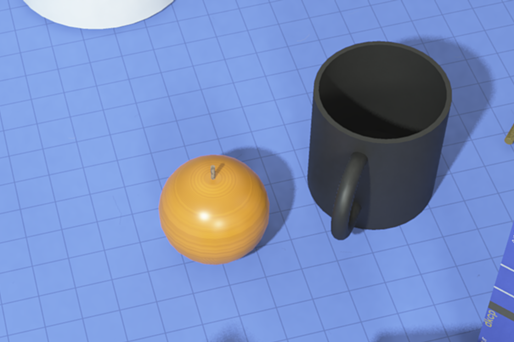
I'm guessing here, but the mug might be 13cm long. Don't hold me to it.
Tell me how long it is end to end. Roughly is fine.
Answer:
11cm.
